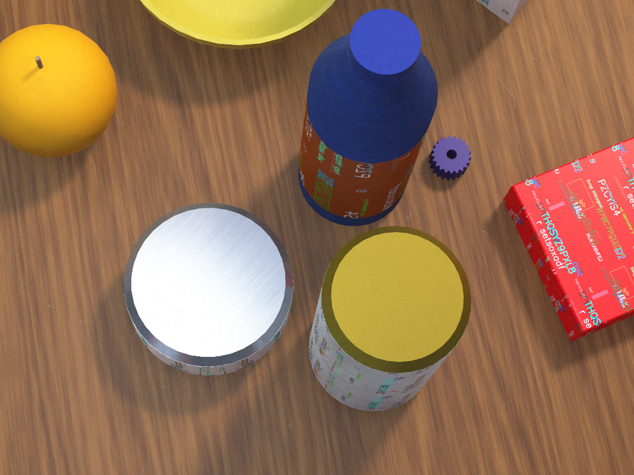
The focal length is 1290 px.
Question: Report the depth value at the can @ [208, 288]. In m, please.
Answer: 0.647m

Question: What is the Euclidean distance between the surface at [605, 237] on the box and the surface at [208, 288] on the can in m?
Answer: 0.208m

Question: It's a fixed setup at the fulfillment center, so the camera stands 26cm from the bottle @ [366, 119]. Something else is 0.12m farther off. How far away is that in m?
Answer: 0.38m

